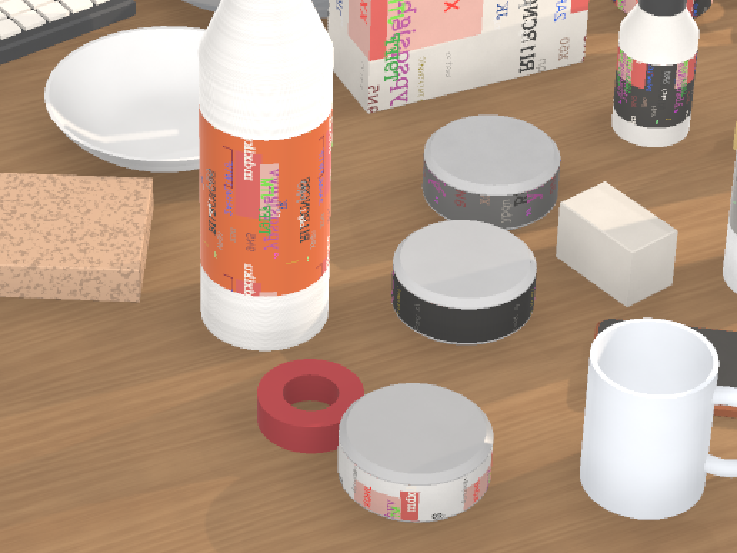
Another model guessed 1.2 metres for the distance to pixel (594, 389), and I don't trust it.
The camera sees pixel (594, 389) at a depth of 1.59 metres.
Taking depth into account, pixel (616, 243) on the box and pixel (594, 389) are 0.18 metres apart.
